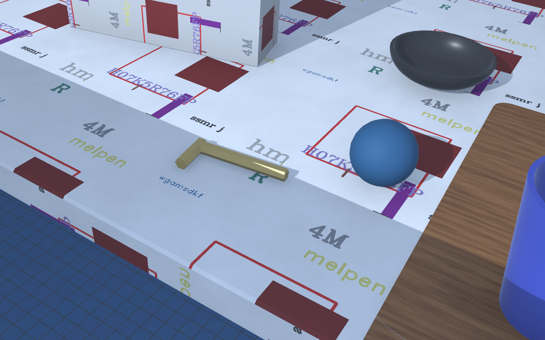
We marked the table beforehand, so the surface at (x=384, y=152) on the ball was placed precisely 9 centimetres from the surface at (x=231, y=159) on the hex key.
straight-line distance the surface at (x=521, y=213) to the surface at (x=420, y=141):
14 centimetres
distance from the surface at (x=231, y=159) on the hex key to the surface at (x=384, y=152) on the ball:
9 centimetres
